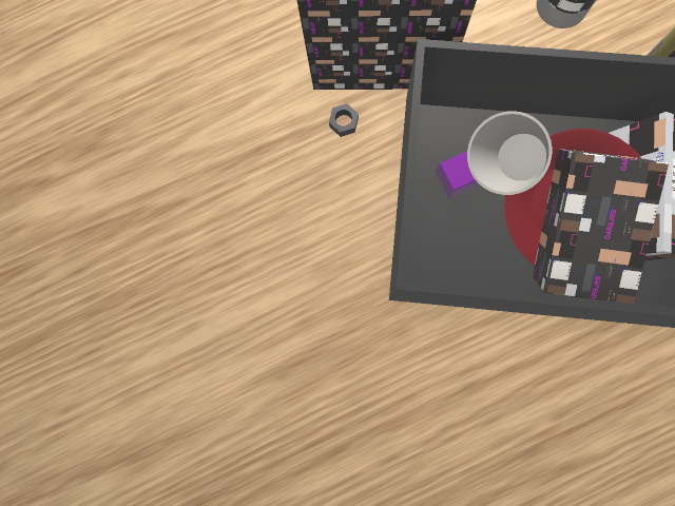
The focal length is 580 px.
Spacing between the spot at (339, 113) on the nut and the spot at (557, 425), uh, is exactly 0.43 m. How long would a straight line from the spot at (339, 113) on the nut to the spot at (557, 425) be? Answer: 0.43 m
